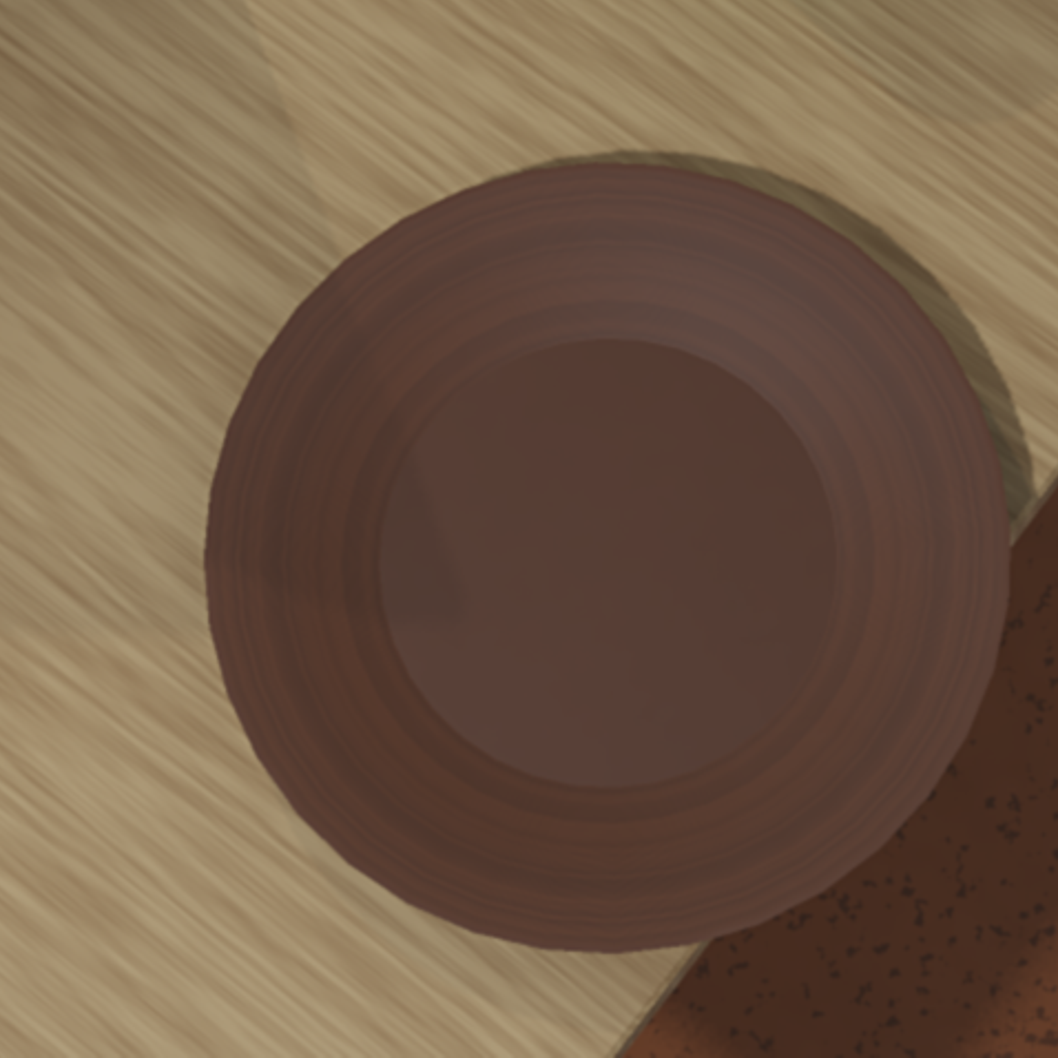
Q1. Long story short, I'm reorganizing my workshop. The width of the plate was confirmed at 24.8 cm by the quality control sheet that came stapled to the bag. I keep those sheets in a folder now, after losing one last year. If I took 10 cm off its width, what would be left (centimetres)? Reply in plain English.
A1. That comes to 14.8 cm.

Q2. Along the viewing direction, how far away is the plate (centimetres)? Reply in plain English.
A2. In camera coordinates, the plate has a depth of 112.9 cm.

